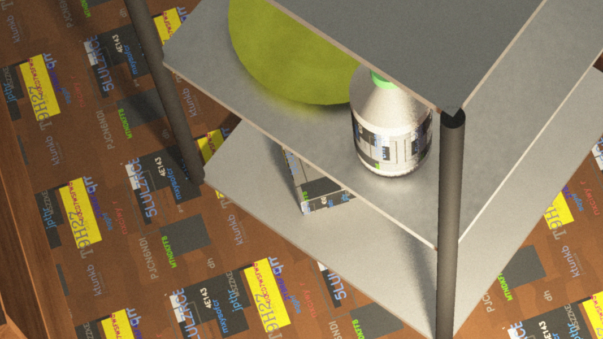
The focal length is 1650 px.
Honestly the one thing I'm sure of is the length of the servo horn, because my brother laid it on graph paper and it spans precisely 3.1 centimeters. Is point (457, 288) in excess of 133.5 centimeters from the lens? yes
